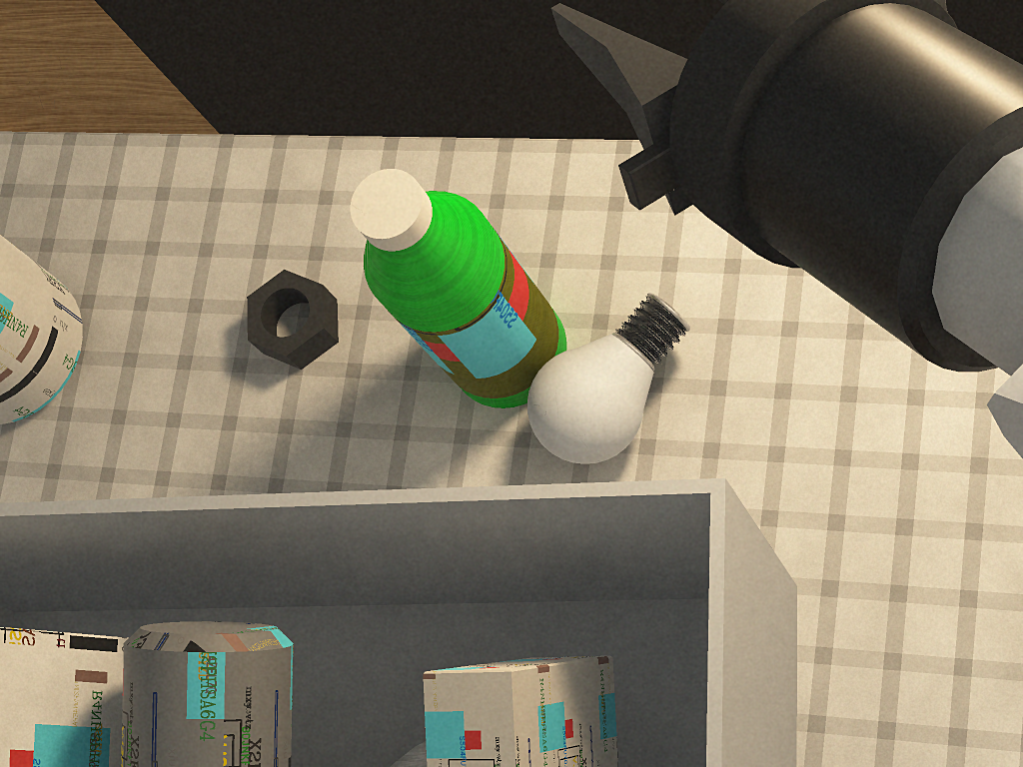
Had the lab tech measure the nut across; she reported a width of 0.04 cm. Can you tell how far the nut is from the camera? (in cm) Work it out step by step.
0.04 cm can't be right, so I'll go by the picture.
True size ~ 4.3 cm
Endpoints: (256, 347), (329, 292)
Size in the image = sqrt((329 - 256)**2 + (347 - 292)**2) = 91 px
Focal length ~ 2210 px
Distance = focal length * true size / size in the image = 2210 * 4.3 / 91 = 104.4 cm
